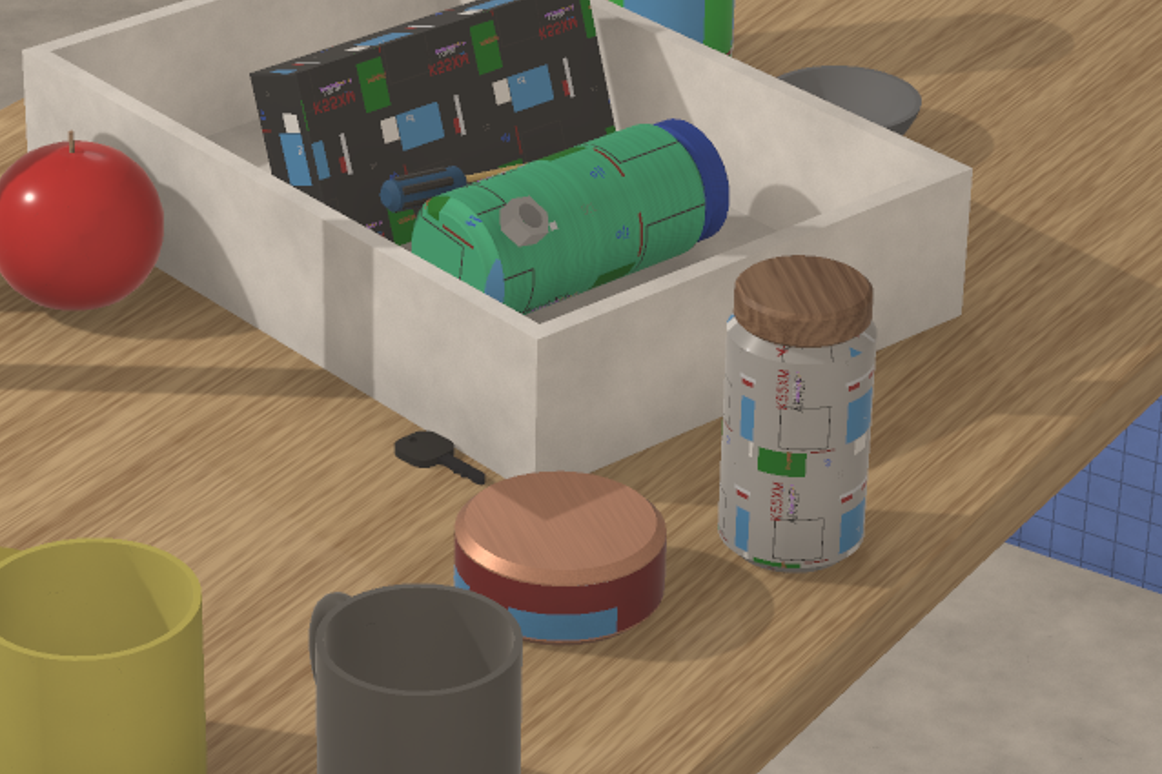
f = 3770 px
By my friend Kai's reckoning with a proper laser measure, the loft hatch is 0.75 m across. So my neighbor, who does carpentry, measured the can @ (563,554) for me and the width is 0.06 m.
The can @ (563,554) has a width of 0.06 m.
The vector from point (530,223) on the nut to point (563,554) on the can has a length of 0.18 m.
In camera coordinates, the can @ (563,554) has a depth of 1.06 m.
